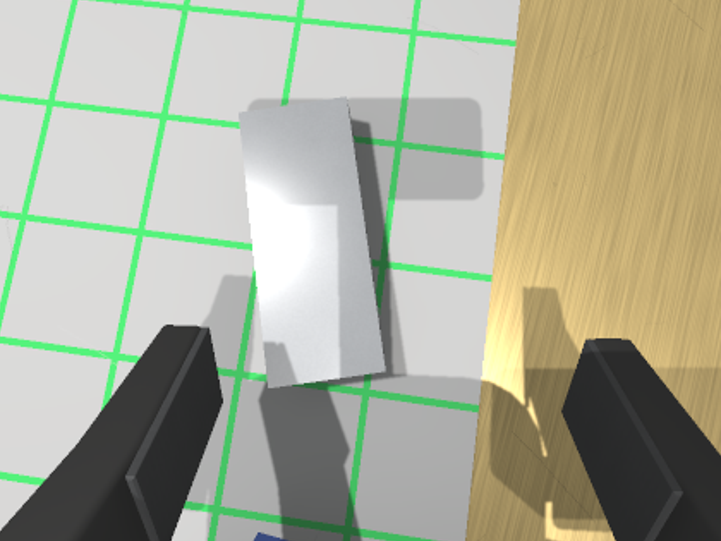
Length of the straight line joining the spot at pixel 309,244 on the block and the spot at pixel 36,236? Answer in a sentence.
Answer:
In the real scene, the spot at pixel 309,244 on the block and the spot at pixel 36,236 are separated by 9.3 cm, point to point.
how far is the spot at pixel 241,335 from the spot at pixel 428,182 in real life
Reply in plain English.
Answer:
Straight-line distance, the spot at pixel 428,182 to the spot at pixel 241,335: 7.6 cm.
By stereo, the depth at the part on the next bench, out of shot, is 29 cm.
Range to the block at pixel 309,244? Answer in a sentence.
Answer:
In camera coordinates, the block at pixel 309,244 has a depth of 13 cm.
